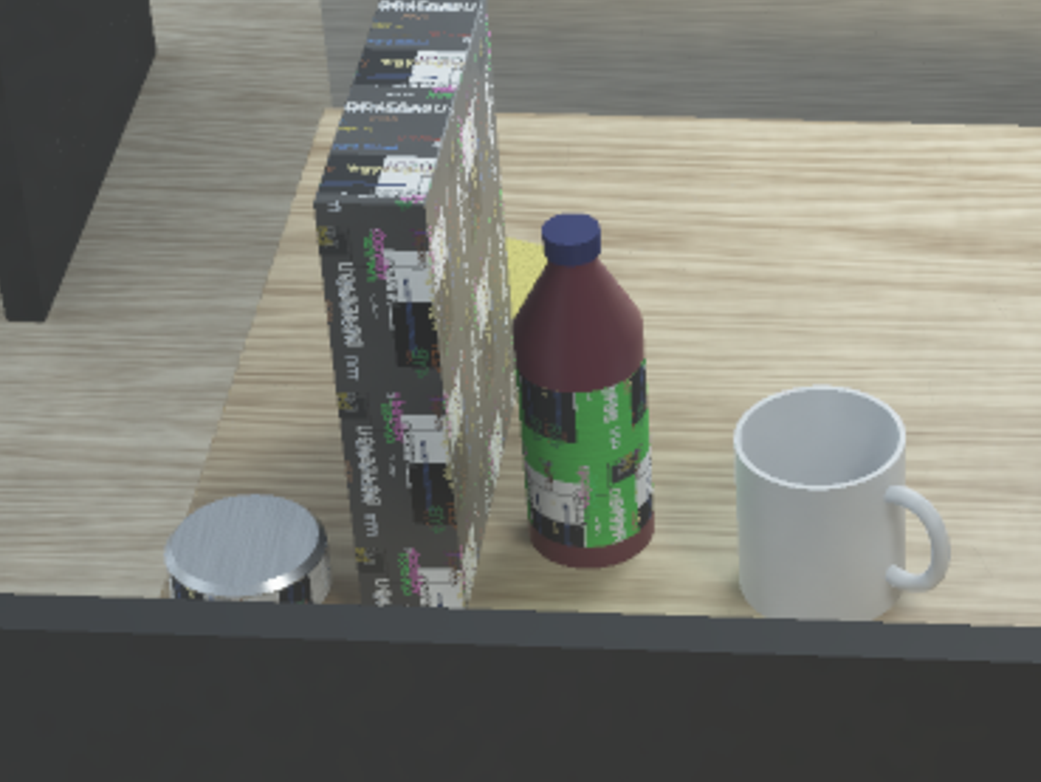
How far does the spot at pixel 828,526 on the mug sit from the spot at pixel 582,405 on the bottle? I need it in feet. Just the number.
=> 0.5
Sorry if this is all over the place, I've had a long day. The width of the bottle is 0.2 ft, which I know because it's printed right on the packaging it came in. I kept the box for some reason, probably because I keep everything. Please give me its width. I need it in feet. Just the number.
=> 0.2
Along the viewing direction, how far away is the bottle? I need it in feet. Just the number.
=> 5.9
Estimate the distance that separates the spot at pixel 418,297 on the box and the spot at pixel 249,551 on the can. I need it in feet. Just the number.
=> 0.6
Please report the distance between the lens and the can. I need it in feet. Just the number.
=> 6
